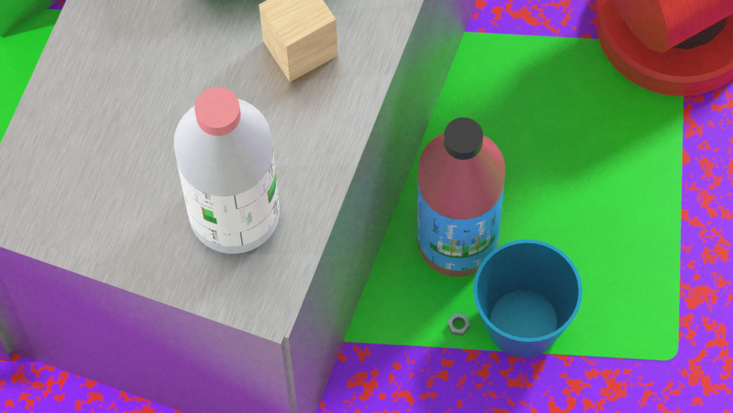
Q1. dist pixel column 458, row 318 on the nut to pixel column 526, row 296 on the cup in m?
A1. 0.06 m

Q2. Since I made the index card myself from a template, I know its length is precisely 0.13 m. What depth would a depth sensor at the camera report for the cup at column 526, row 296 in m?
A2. 2.07 m

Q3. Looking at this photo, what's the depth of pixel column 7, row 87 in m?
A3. 2.16 m

